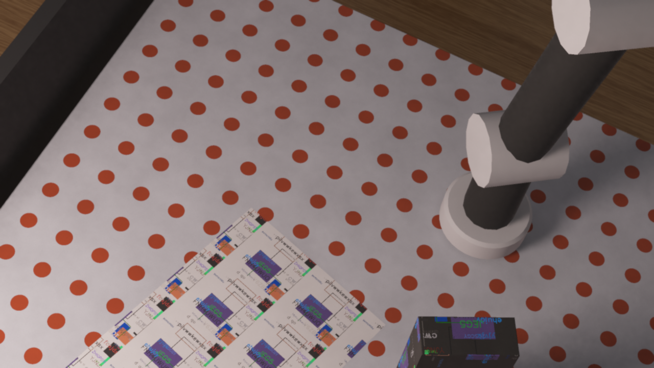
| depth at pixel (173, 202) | 1.5 metres |
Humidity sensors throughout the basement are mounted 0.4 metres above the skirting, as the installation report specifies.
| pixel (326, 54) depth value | 1.6 metres |
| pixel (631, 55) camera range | 2.7 metres |
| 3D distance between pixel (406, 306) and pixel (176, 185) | 0.3 metres |
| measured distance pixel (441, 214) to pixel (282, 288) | 0.2 metres |
